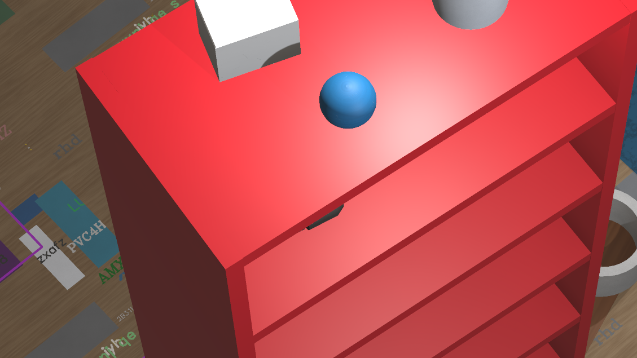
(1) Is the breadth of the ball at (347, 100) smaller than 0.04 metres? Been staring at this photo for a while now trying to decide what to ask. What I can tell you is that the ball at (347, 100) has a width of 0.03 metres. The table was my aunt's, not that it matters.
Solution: yes
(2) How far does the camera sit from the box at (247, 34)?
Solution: approximately 1.3 metres
